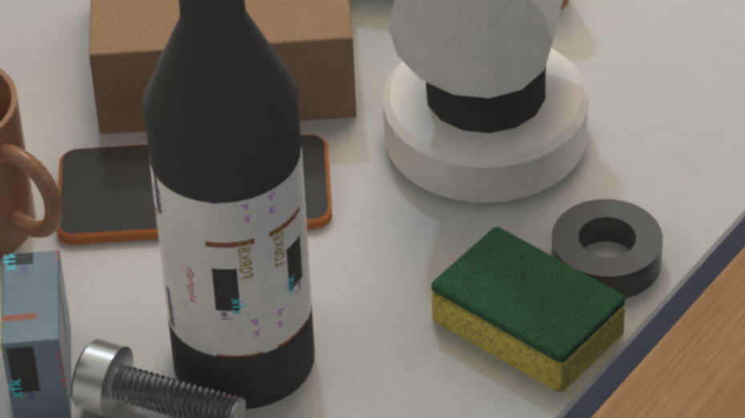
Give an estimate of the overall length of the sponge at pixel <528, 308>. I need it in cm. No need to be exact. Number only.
9
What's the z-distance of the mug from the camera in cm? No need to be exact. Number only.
149
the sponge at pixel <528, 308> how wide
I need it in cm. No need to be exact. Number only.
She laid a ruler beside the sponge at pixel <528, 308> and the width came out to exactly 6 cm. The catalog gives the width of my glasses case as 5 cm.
6
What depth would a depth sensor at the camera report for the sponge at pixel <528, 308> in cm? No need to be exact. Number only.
135
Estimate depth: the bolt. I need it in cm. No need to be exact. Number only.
132
